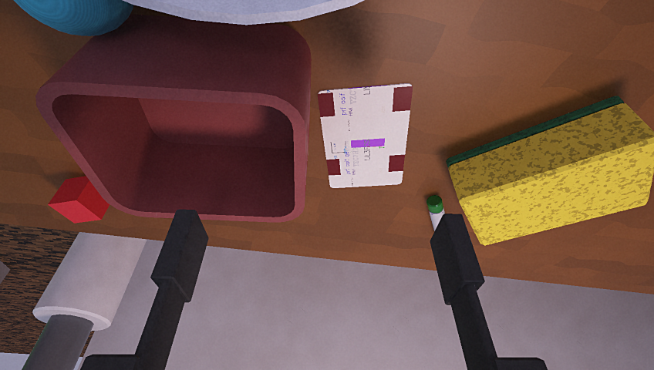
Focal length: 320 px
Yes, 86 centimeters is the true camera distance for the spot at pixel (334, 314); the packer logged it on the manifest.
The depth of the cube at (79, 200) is 30.8 centimeters.
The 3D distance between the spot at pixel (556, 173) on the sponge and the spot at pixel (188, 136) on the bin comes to 29.7 centimeters.
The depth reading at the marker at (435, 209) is 34 centimeters.
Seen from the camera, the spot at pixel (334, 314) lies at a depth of 86 centimeters.
